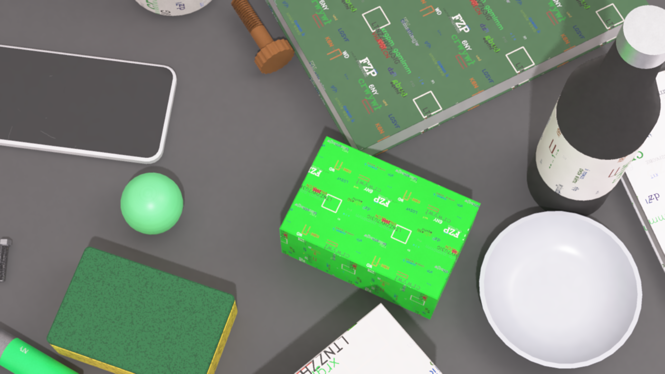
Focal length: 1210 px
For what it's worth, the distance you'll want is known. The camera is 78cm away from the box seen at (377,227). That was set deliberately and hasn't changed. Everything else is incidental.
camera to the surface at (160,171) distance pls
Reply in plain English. That's 84.9cm.
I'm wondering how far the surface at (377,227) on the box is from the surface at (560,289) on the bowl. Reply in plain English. I get 13.8cm.
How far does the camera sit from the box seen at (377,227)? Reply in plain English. That's given as 78cm.
